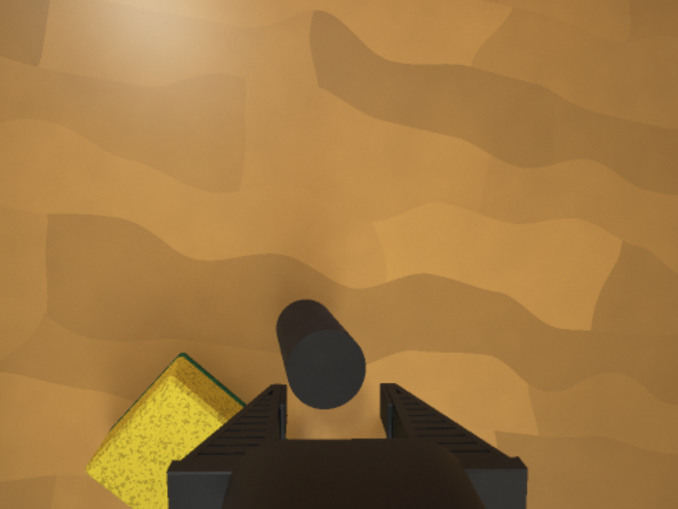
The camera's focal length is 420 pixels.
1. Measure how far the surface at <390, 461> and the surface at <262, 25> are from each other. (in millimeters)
215 mm
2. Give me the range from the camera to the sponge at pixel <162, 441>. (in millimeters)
190 mm
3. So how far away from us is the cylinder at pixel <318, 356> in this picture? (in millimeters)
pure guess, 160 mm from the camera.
173 mm
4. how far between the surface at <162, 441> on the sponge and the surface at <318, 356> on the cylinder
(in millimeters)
86 mm
